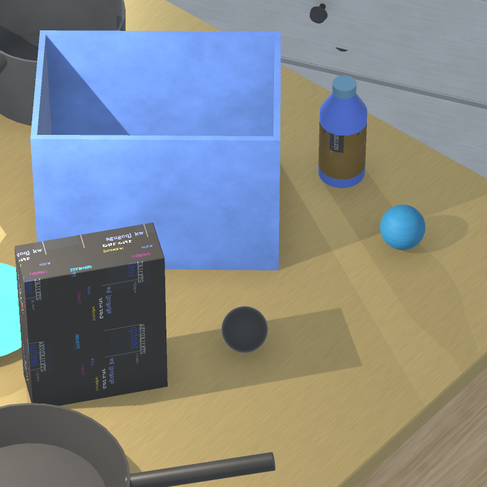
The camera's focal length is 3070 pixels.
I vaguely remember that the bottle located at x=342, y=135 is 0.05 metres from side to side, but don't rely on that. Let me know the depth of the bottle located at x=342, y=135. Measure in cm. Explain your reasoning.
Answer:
Physical size ≈ 5.9 cm
Endpoints: (319, 130), (366, 132)
Apparent size = √((366 - 319)² + (132 - 130)²) = 47 px
Depth = focal length × physical size / apparent size = 3070 × 5.9 / 47 = 385.4 cm
